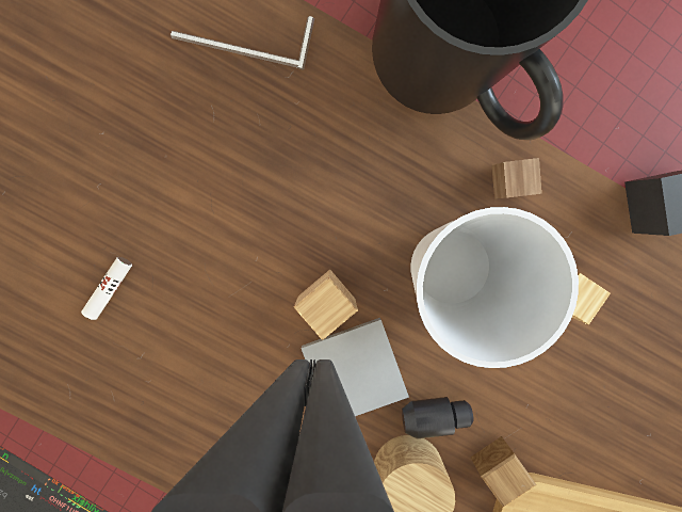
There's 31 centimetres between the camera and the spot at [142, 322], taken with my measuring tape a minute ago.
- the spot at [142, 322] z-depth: 31 centimetres
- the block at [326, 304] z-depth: 27.1 centimetres
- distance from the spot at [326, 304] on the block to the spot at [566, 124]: 19.5 centimetres
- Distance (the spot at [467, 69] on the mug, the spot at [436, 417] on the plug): 20.6 centimetres
